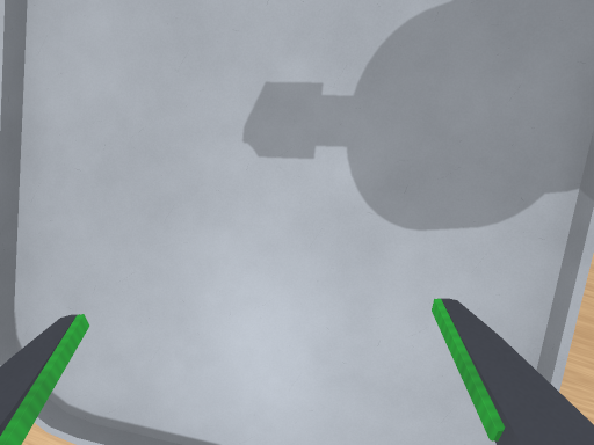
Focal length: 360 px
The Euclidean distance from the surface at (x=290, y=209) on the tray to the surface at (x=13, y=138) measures 152 millimetres.
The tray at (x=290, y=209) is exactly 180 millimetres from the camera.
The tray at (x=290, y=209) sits 180 millimetres from the camera.
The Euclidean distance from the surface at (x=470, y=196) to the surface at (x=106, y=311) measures 197 millimetres.
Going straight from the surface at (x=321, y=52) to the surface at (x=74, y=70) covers 127 millimetres.
